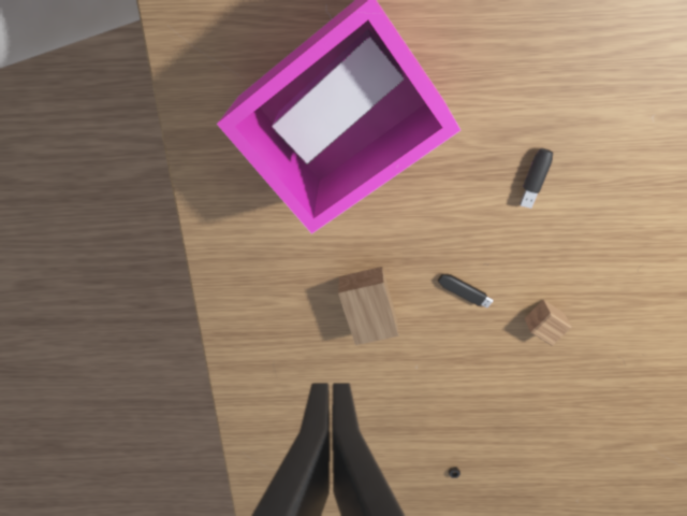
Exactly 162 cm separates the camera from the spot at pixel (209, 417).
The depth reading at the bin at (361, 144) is 41 cm.
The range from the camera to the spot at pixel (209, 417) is 162 cm.
